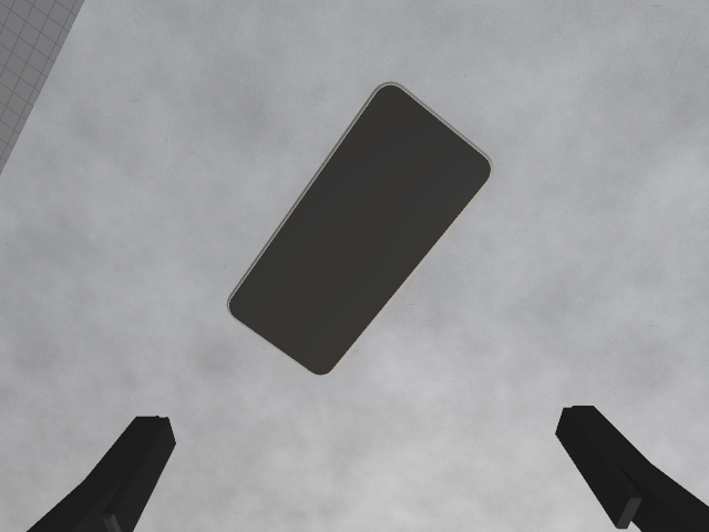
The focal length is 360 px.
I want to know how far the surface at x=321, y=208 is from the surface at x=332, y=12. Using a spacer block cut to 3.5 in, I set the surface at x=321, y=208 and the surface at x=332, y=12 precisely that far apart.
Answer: 3.5 in.
